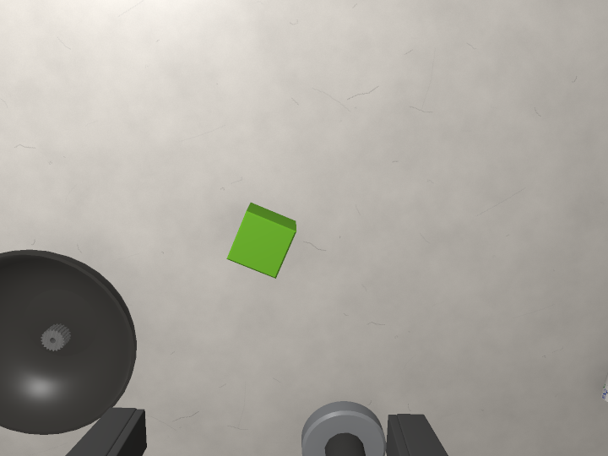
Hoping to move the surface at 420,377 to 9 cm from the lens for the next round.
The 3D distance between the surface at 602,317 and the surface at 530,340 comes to 8 cm.
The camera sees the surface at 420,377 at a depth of 50 cm.
